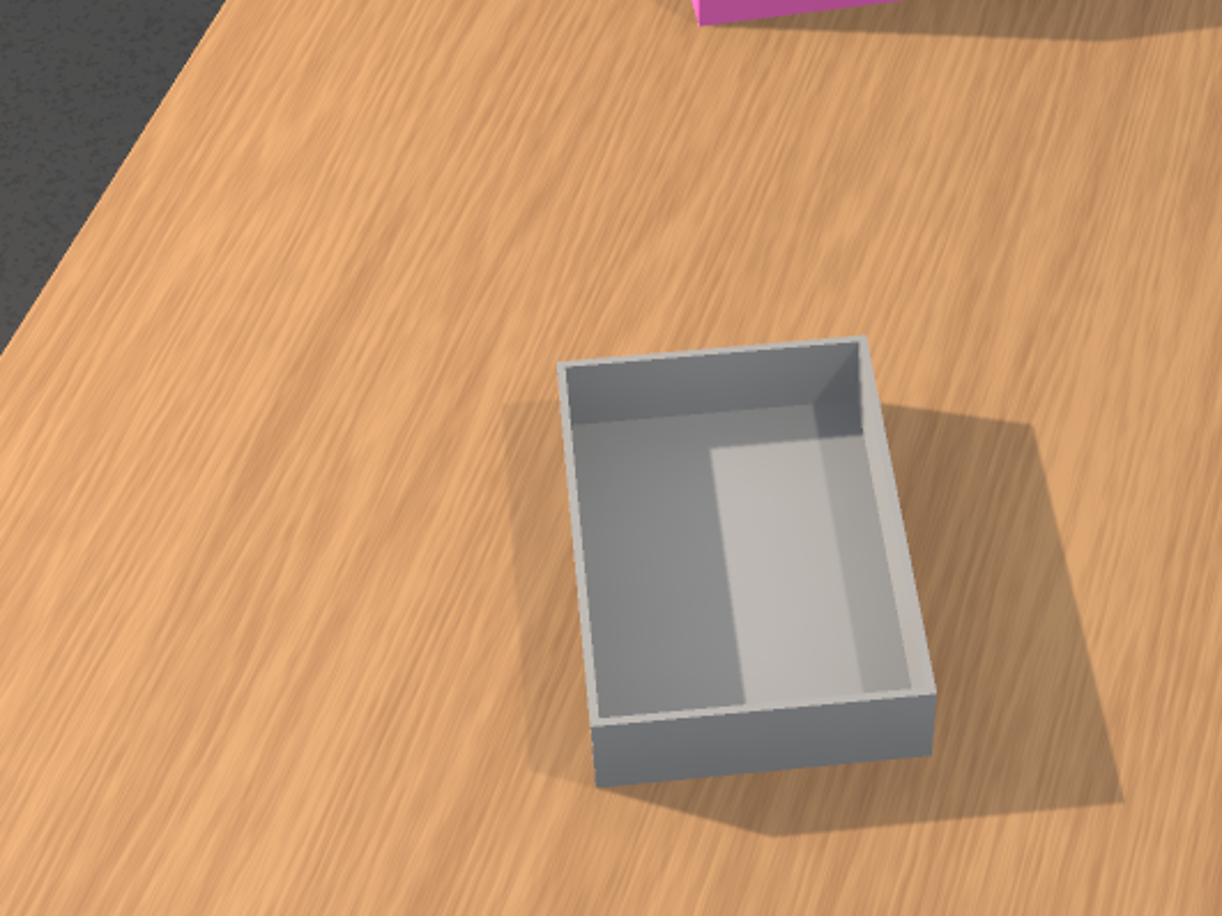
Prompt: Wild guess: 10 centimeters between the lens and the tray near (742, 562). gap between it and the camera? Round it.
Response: 79 centimeters

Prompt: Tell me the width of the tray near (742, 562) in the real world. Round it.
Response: 10 centimeters

